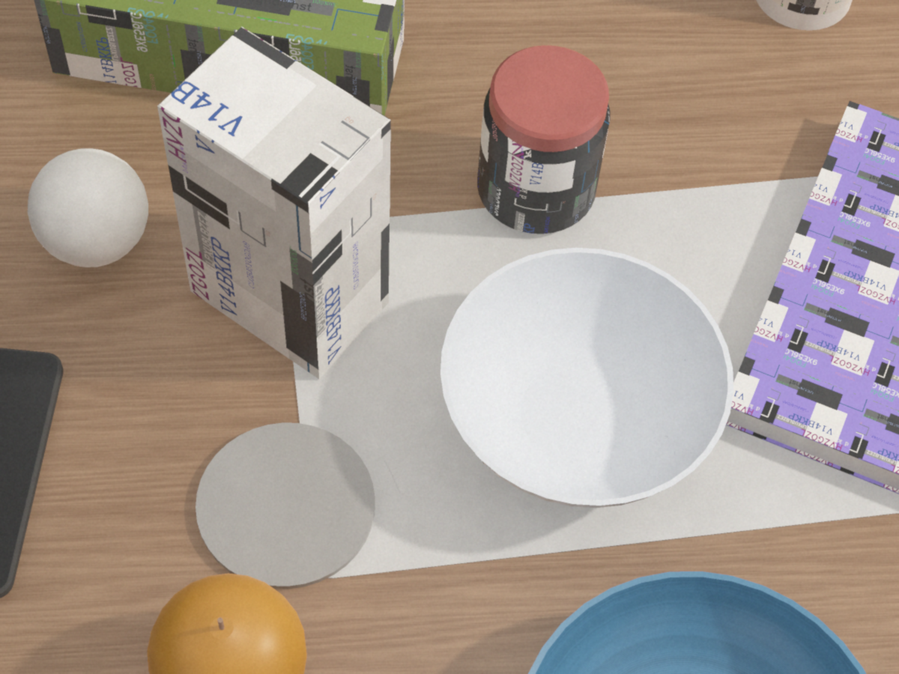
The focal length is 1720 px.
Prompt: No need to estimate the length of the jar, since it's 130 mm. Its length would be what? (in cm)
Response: 13

